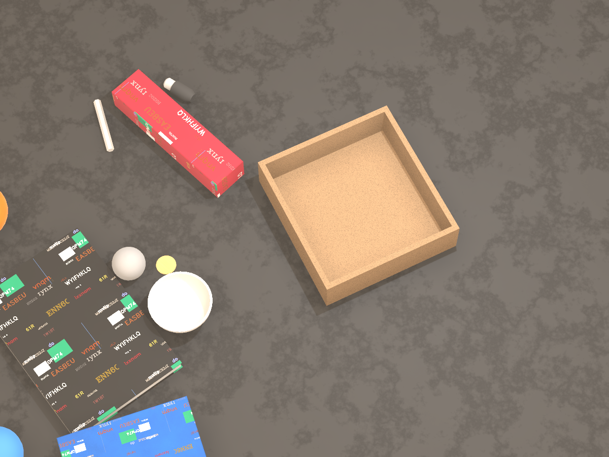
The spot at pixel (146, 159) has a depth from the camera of 2 m.
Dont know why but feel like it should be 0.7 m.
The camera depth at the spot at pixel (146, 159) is 2 m.
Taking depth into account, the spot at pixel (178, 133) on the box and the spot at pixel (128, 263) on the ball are 0.2 m apart.
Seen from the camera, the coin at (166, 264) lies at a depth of 2 m.
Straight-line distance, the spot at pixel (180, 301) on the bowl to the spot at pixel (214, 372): 0.1 m.
